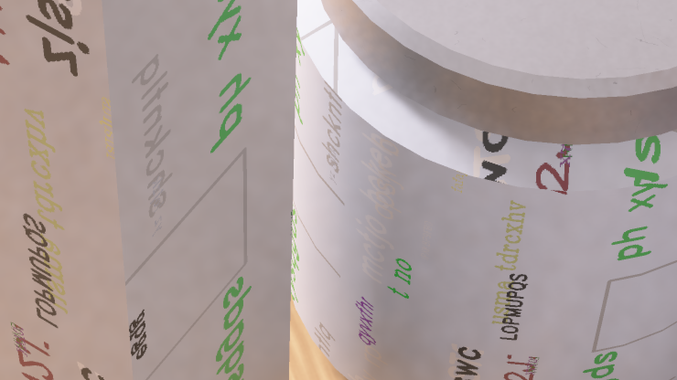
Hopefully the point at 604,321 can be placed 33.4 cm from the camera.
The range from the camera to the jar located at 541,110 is 32.2 cm.
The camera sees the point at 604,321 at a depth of 36.2 cm.
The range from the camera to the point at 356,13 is 33.1 cm.
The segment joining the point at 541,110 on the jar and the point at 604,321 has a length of 5.4 cm.
